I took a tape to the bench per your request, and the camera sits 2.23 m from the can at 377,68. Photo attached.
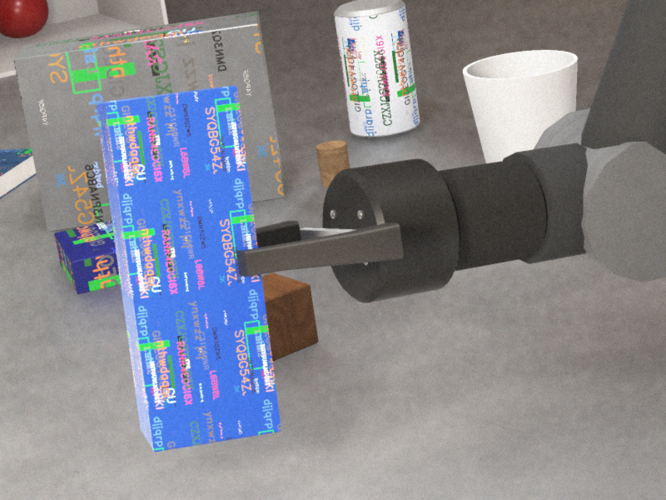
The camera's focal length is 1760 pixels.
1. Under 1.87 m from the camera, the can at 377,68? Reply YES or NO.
NO
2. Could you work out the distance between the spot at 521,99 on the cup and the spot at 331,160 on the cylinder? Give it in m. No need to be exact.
0.29
